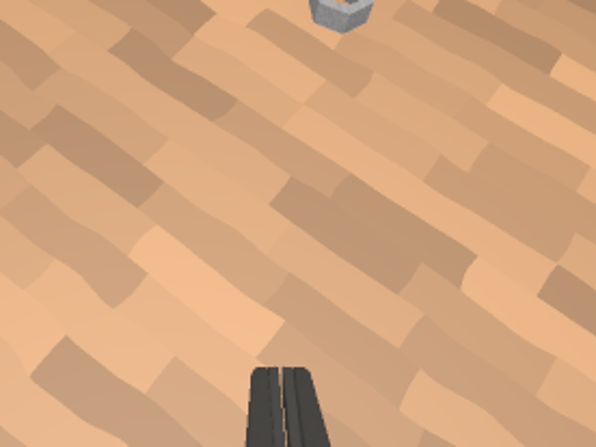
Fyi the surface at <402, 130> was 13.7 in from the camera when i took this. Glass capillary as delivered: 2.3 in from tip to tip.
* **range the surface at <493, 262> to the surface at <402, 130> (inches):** 2.5
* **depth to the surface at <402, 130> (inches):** 13.7
